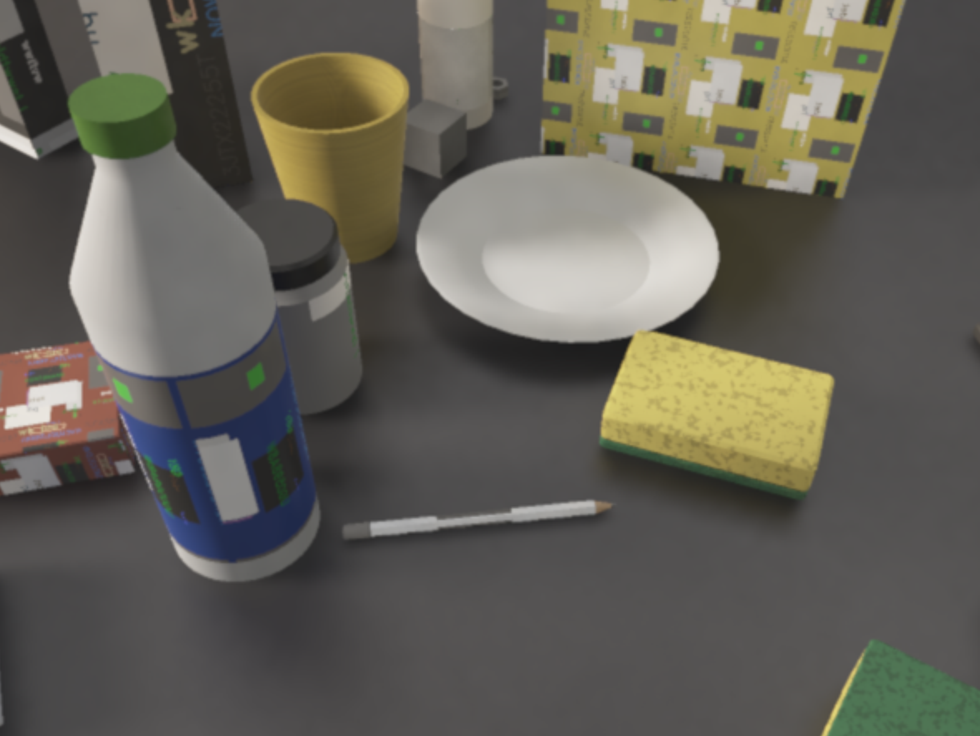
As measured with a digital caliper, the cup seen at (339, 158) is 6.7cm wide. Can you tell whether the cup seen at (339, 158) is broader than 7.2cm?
nope

